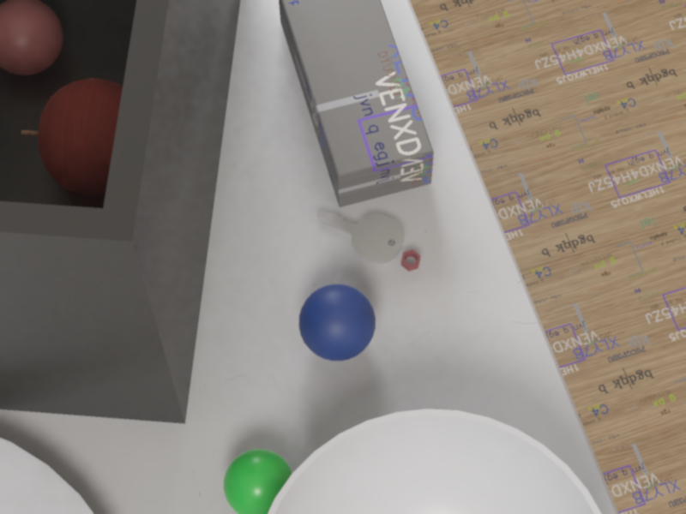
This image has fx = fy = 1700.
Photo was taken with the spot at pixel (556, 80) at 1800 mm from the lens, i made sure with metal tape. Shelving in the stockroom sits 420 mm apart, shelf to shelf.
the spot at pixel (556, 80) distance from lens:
1800 mm.
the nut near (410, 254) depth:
892 mm.
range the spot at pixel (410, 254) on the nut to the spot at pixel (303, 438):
114 mm.
